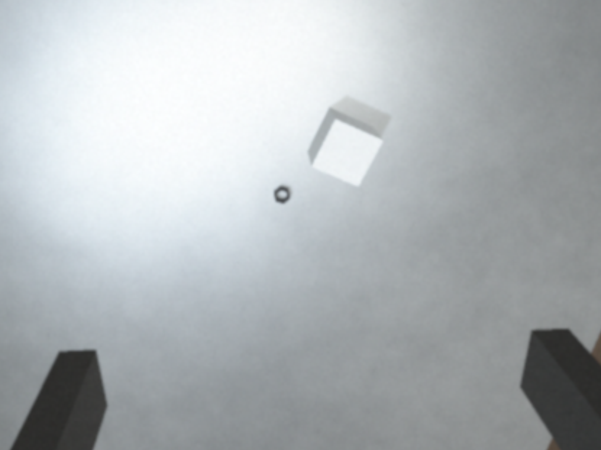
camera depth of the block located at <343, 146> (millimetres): 406
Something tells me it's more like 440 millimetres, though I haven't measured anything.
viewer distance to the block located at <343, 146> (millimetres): 406
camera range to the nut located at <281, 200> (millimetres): 458
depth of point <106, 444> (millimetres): 566
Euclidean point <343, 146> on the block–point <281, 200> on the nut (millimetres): 80
